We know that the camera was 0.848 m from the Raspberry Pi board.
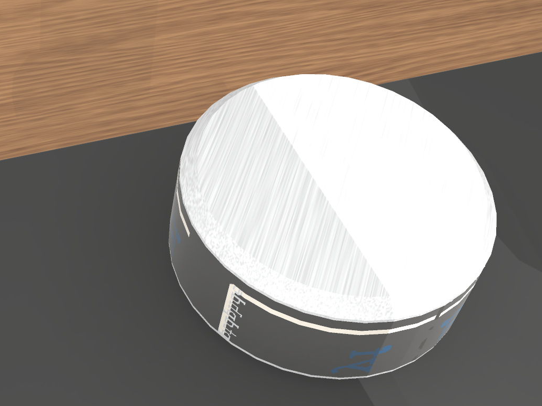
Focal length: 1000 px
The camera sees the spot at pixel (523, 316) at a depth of 0.286 m.
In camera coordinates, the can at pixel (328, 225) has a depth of 0.248 m.
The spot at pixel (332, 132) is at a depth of 0.27 m.
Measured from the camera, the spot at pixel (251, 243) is 0.24 m away.
